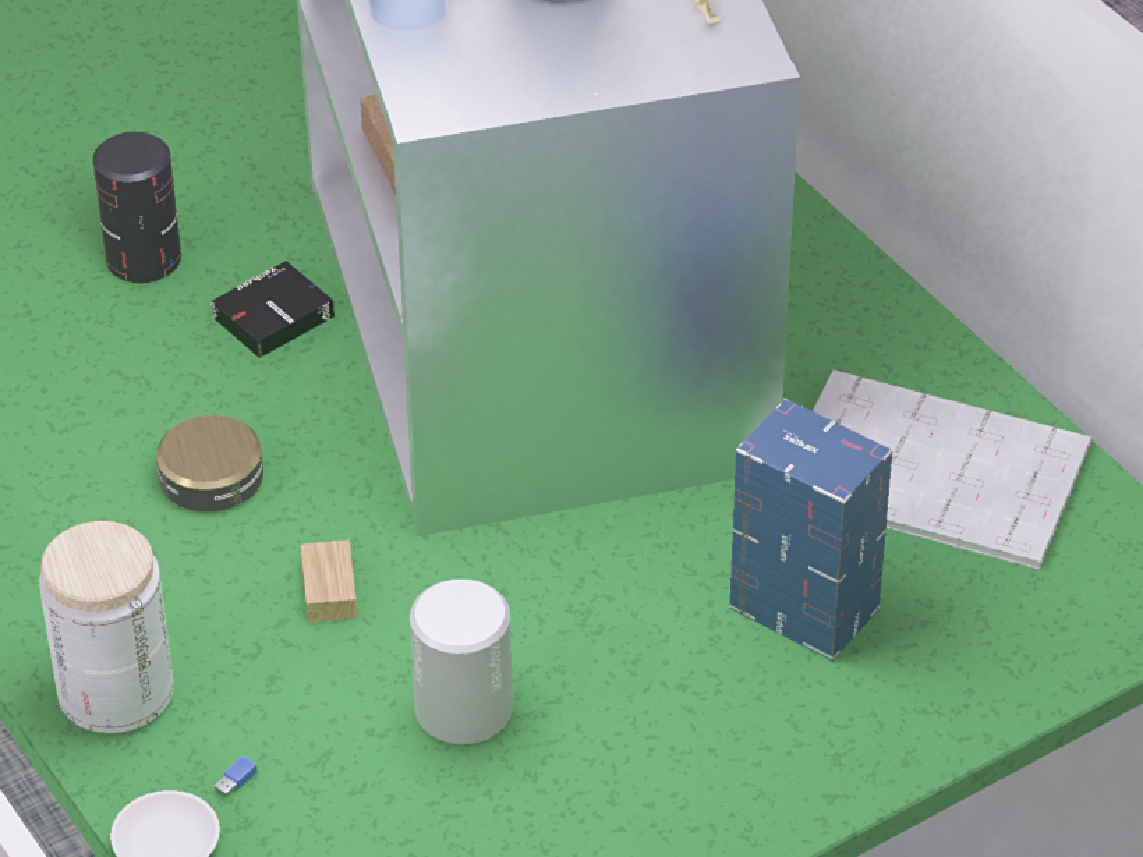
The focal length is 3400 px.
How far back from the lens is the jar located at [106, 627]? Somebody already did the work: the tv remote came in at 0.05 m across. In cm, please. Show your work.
Physical span ~ 8.7 cm
Opposite edges: (47, 636), (164, 617)
Span in the image = sqrt((164 - 47)**2 + (636 - 617)**2) = 119 px
Depth = focal length * physical span / span in the image = 3400 * 8.7 / 119 = 248.6 cm
